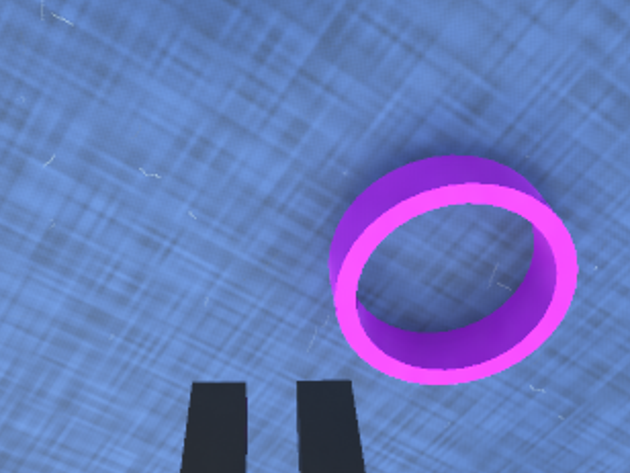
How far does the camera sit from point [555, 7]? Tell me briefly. Around 9.8 in.
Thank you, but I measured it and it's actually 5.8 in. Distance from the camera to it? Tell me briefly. Using the given value, 5.8 in.
